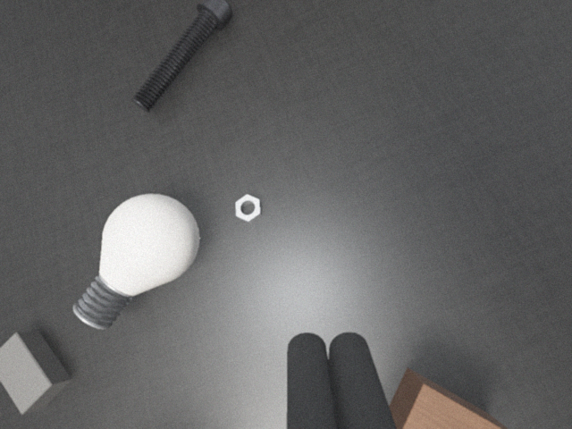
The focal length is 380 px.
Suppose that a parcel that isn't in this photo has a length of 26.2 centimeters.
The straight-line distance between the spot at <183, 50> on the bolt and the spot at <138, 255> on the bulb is 16.1 centimeters.
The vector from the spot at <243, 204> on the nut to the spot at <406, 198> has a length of 10.9 centimeters.
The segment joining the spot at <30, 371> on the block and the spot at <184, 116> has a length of 19.9 centimeters.
